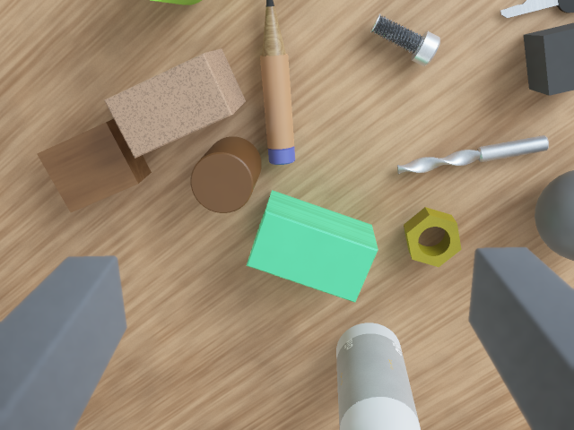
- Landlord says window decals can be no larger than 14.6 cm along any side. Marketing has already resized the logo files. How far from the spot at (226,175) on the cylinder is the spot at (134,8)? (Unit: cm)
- roughly 12.1 cm
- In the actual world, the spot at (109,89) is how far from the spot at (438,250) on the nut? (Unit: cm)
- roughly 23.7 cm
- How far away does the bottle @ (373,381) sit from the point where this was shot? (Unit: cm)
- roughly 34.1 cm
